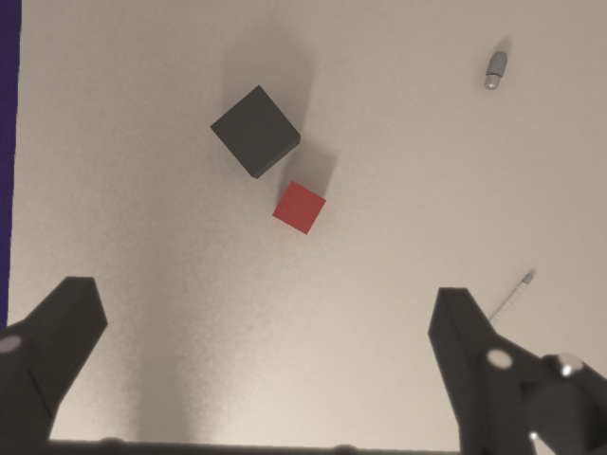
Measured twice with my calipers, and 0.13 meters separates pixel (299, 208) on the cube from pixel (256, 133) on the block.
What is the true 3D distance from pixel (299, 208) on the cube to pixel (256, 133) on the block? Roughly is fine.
0.13 meters

